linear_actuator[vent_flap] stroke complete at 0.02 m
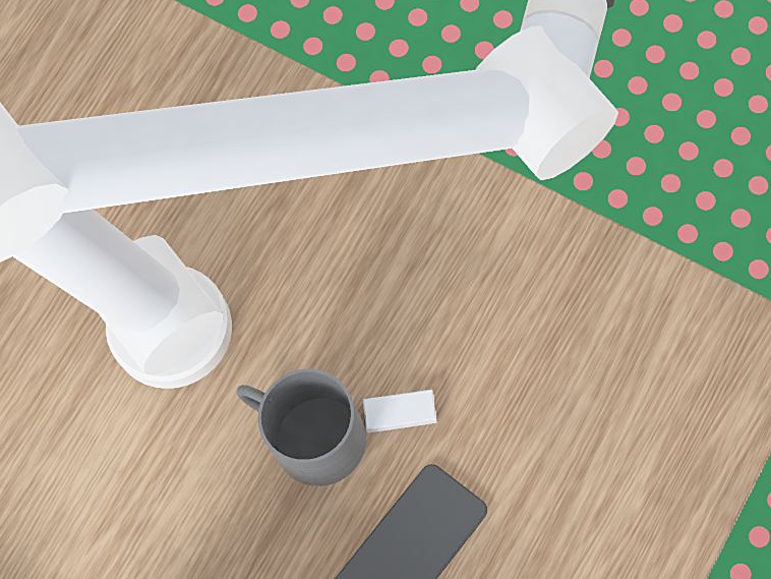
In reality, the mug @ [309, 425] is 0.09 m wide.
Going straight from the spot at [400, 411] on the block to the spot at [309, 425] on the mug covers 0.09 m.
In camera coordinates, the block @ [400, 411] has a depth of 1.97 m.
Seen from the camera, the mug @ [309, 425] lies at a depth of 1.98 m.
